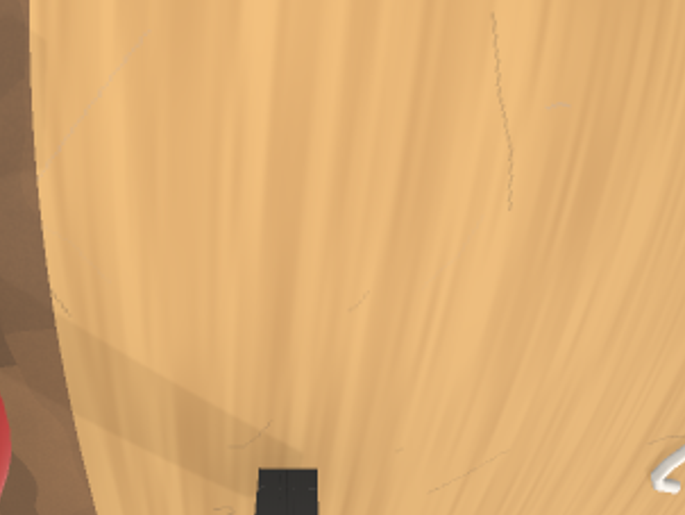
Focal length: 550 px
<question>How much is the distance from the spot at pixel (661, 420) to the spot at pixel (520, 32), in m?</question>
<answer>0.119 m</answer>
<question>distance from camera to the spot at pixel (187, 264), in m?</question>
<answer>0.092 m</answer>
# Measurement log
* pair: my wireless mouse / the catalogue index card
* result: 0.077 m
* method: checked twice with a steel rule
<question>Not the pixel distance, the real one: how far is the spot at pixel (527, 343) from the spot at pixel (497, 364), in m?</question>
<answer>0.008 m</answer>
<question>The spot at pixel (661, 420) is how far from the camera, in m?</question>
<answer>0.14 m</answer>
